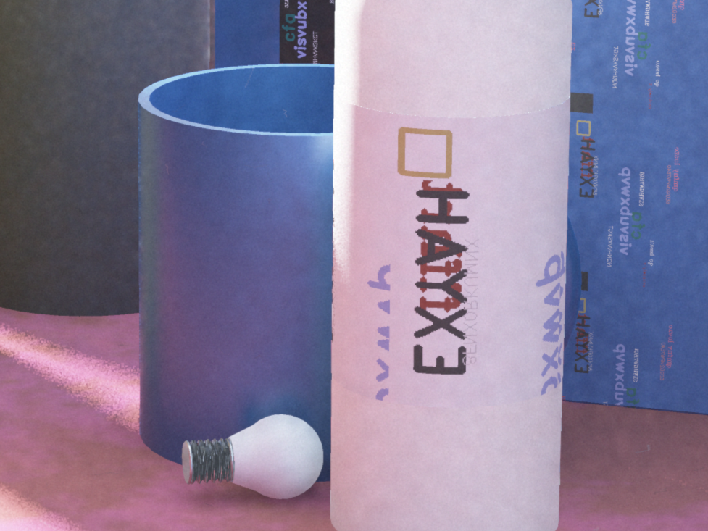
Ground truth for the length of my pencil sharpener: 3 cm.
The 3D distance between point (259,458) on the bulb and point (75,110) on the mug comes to 20 cm.
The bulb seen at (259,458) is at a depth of 97.8 cm.
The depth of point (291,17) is 127.6 cm.
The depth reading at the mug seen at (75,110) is 114.1 cm.
